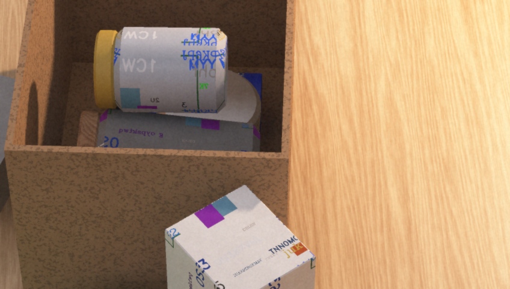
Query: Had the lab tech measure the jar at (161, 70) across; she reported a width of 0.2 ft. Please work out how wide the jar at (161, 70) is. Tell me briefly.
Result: The width across the jar at (161, 70) works out to 0.2 ft.
